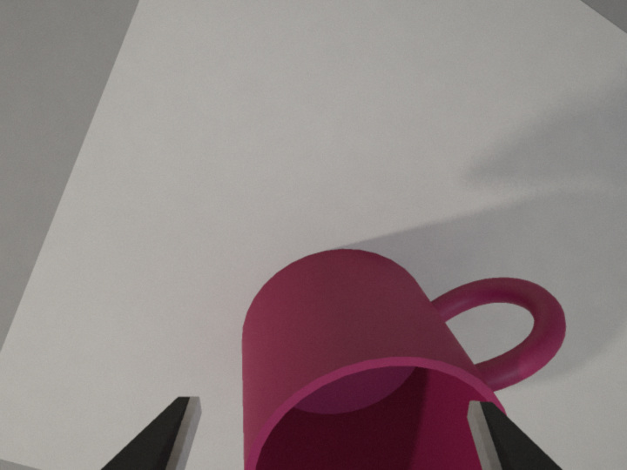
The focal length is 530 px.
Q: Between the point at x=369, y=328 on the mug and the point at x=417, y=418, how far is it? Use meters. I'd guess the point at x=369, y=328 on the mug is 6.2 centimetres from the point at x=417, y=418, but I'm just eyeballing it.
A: 0.081
